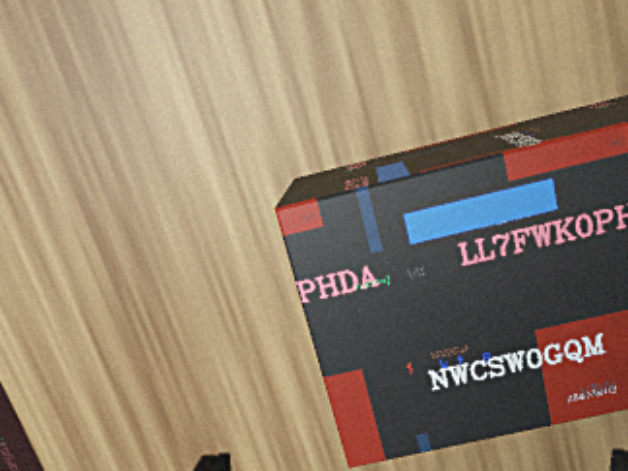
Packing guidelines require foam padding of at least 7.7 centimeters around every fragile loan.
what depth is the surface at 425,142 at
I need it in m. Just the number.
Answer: 0.218
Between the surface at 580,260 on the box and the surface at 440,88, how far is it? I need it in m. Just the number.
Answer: 0.078
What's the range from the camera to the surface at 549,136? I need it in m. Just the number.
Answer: 0.166
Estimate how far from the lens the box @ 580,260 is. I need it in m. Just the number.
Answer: 0.165
